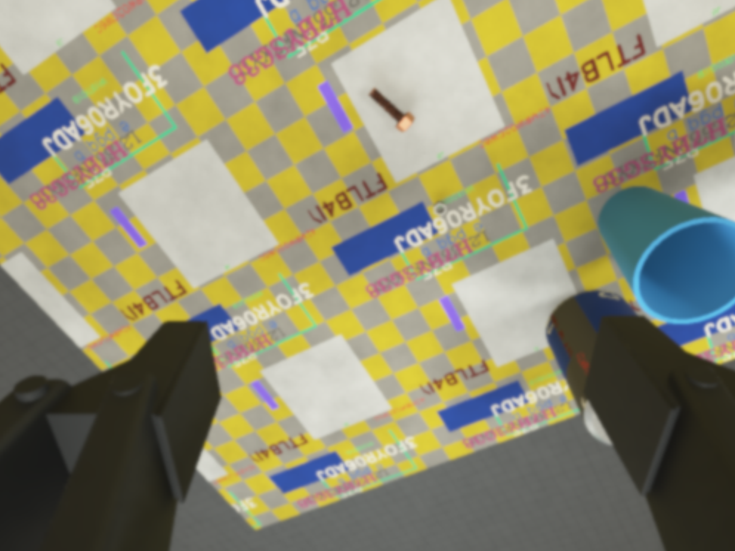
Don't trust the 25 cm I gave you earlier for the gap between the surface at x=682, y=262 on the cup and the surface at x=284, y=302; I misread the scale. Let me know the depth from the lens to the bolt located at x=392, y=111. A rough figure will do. 36 cm.
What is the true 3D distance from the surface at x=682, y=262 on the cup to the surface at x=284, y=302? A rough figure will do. 31 cm.
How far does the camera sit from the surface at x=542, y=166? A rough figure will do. 39 cm.
